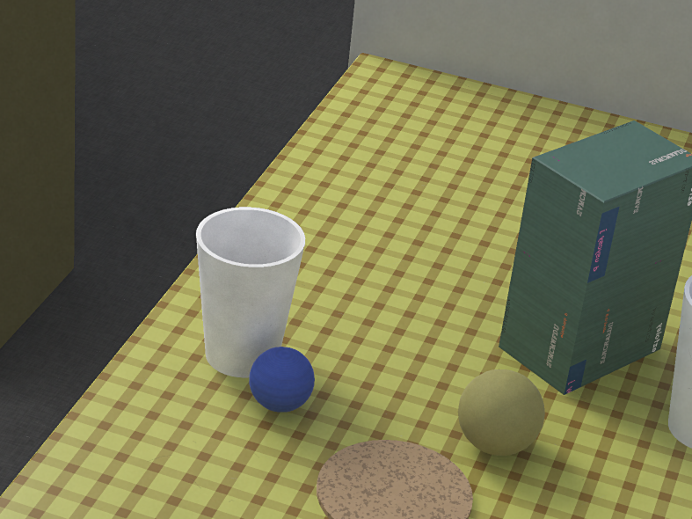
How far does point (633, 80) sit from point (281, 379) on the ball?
21.2 inches
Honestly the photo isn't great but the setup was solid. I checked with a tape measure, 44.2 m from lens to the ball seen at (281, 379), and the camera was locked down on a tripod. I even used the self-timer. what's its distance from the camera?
About 44.2 inches, going by the photo. Is 44.2 m a typo?
